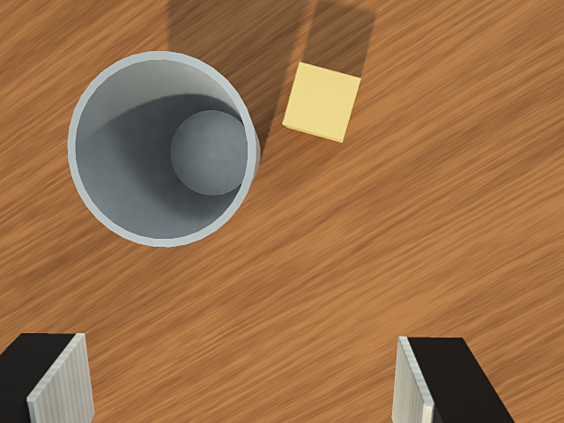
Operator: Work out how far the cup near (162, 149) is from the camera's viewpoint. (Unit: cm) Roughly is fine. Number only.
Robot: 25
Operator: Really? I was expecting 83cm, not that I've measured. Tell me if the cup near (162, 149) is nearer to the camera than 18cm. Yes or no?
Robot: No.
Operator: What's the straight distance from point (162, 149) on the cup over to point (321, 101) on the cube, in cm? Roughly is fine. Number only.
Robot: 8
